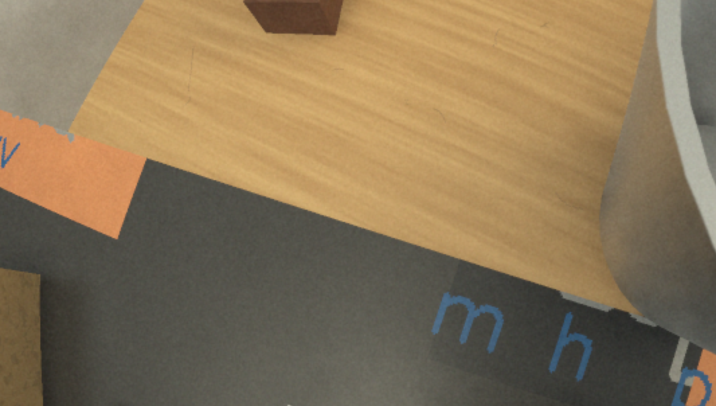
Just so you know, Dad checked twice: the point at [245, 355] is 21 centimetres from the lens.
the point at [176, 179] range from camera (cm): 23.1
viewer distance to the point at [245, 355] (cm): 21
